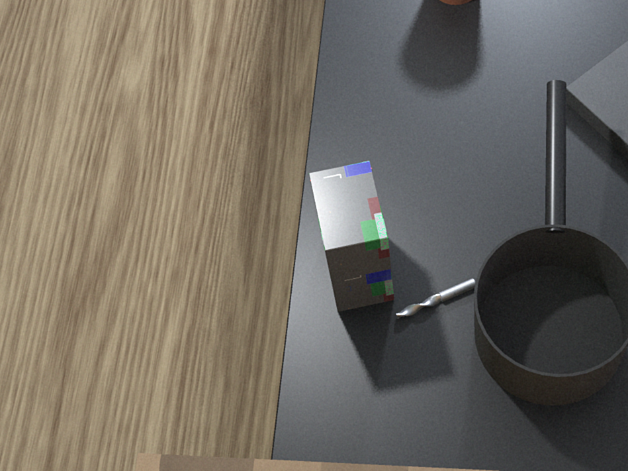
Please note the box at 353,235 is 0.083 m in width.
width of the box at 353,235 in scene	0.083 m.
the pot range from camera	1.695 m.
